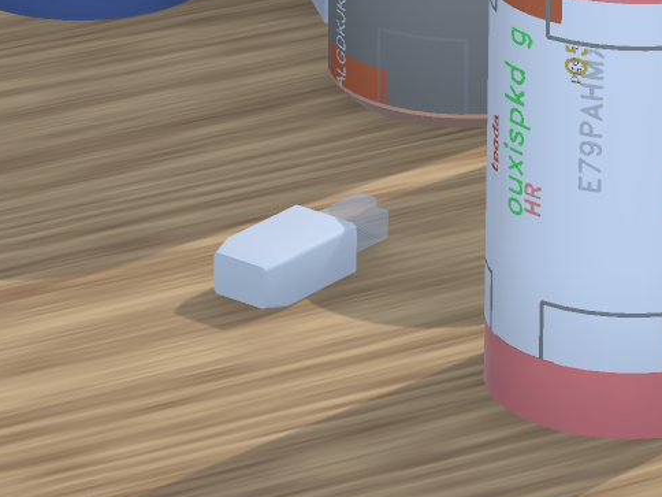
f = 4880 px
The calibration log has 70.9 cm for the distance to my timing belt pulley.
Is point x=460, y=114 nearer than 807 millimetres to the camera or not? nope
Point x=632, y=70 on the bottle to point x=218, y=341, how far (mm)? about 126 millimetres
